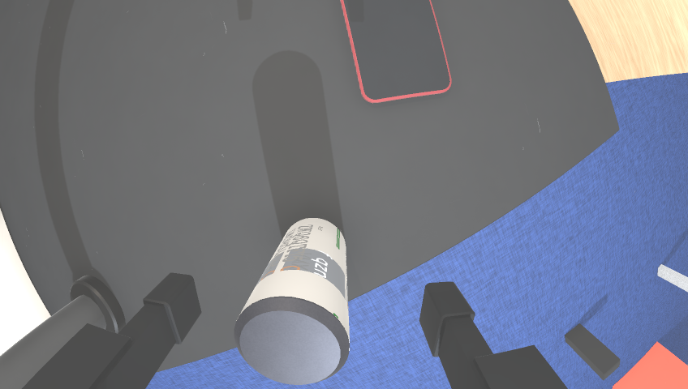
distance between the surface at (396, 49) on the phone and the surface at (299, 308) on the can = 197 mm
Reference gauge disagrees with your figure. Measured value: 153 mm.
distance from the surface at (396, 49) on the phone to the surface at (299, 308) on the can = 153 mm
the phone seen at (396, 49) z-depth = 161 mm
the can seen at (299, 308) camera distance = 85 mm
